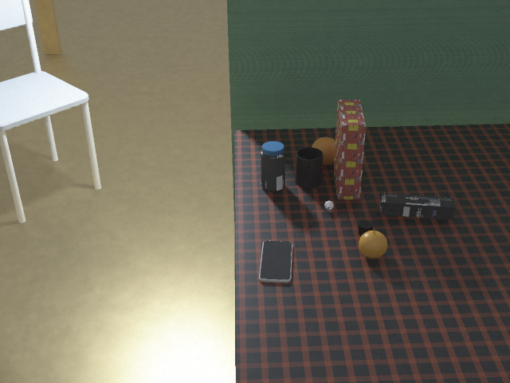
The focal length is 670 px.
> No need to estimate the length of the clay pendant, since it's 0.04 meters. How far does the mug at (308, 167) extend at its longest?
0.12 meters
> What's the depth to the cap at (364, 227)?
1.62 meters
